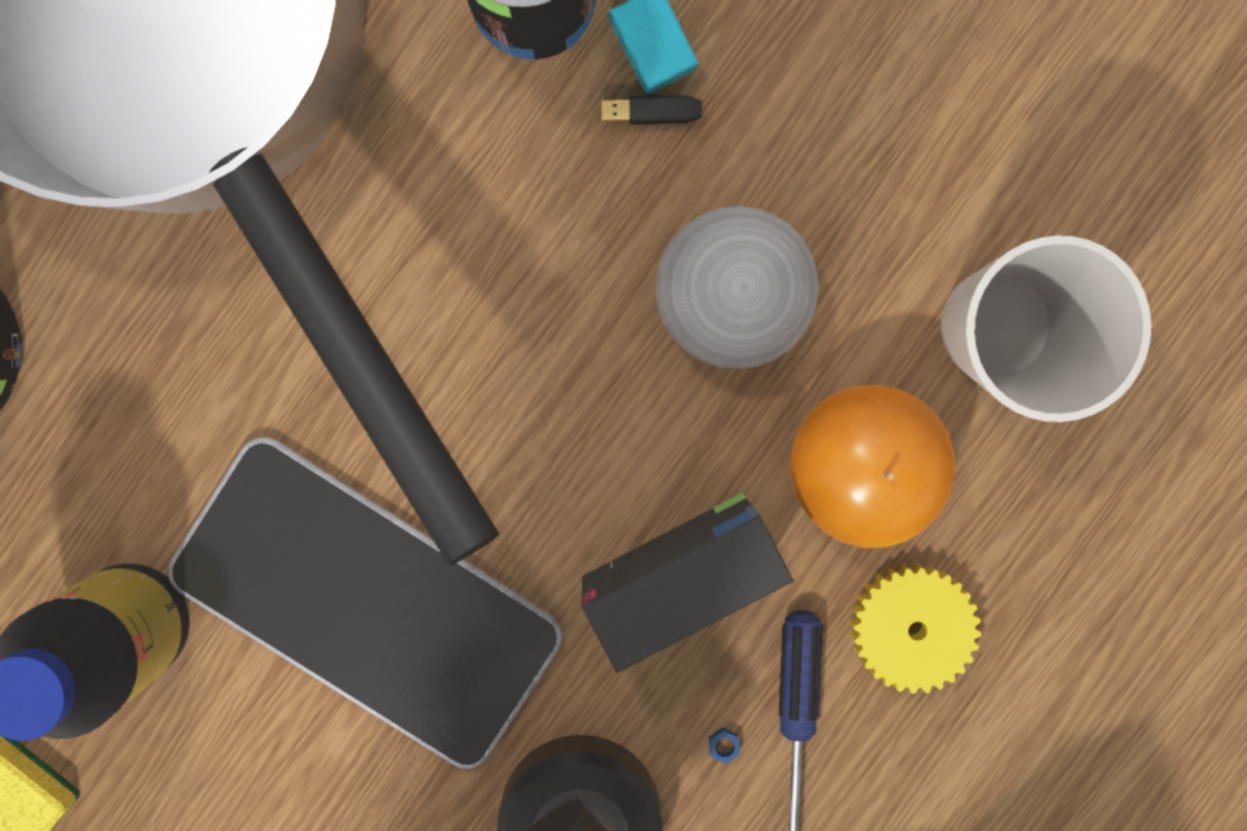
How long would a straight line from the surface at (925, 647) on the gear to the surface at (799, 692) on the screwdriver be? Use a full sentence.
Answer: The vector from the surface at (925, 647) on the gear to the surface at (799, 692) on the screwdriver has a length of 5.8 centimetres.
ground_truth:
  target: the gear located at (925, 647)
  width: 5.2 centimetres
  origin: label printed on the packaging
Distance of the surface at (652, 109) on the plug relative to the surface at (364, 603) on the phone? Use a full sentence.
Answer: In the real scene, the surface at (364, 603) on the phone and the surface at (652, 109) on the plug are separated by 24.4 centimetres, point to point.
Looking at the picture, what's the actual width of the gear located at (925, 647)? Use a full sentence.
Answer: In reality, the gear located at (925, 647) is 5.2 centimetres wide.
